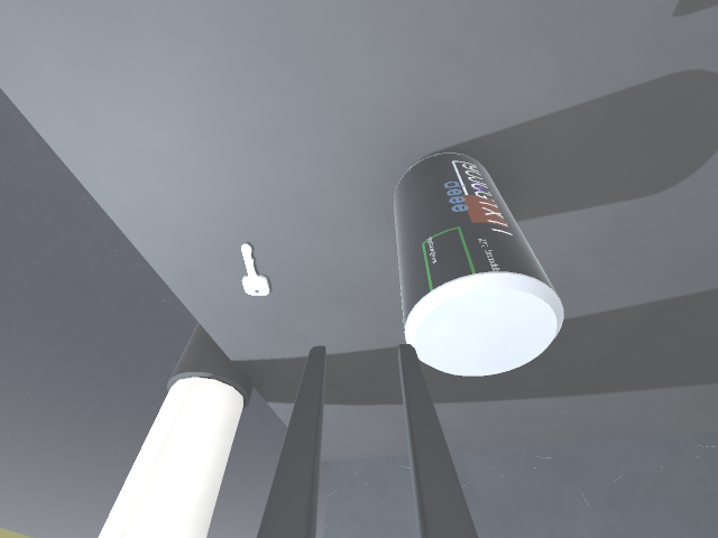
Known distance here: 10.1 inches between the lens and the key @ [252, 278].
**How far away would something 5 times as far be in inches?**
50.5 inches

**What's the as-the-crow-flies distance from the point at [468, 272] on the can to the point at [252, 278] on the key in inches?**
7.1 inches

